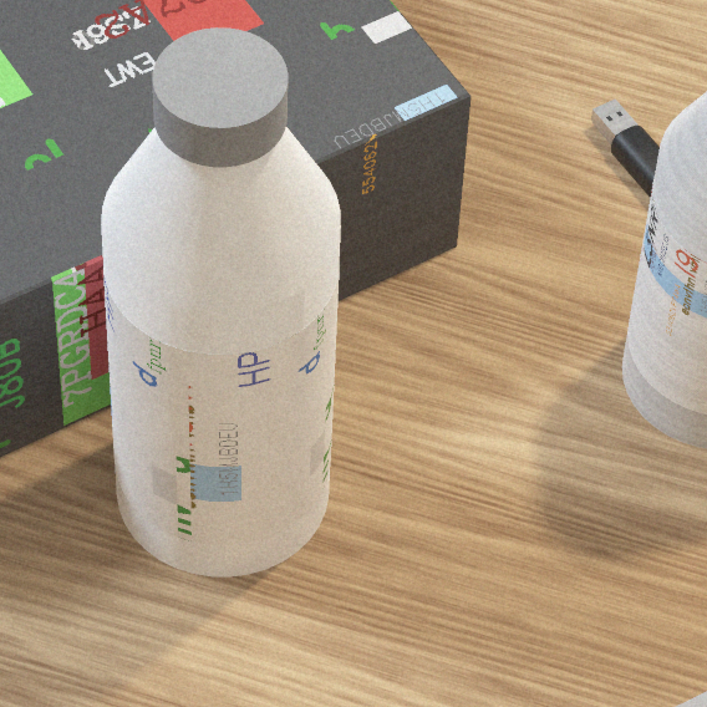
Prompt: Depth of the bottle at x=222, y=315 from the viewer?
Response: 676 millimetres

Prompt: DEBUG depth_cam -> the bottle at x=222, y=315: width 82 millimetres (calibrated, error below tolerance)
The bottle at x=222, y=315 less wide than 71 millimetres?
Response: no

